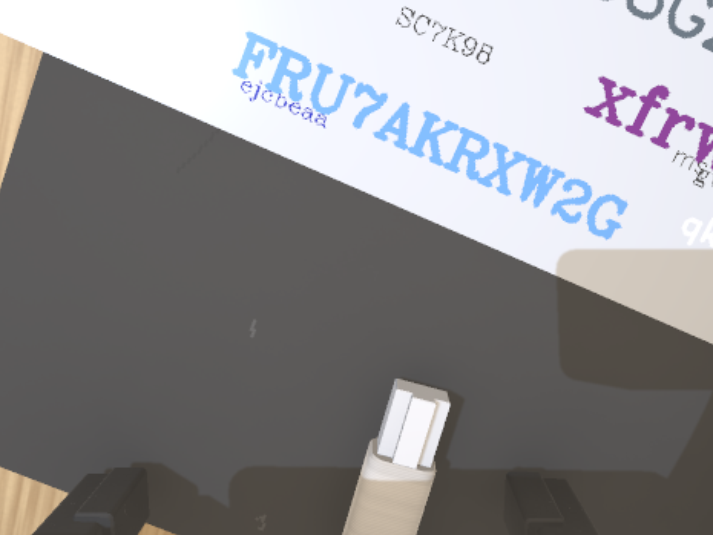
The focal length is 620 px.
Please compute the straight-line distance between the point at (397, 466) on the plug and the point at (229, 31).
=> Roughly 9.4 cm
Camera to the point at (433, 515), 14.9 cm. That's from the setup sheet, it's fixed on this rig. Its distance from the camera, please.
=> 14.9 cm
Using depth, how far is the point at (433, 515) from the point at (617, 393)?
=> Roughly 5.2 cm
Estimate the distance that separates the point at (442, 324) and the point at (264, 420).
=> Roughly 4.7 cm
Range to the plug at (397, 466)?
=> Roughly 13.4 cm
